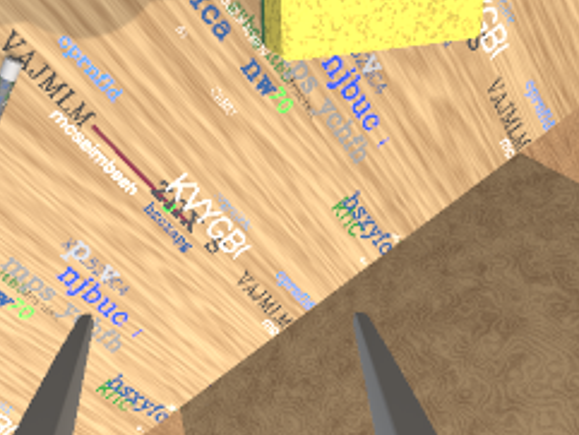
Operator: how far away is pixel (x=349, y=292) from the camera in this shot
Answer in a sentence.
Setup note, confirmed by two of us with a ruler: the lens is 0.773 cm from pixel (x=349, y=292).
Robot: 0.773 cm can't be right. It looks like about 0.773 m.
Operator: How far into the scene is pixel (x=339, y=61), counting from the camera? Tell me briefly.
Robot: Roughly 0.298 m.
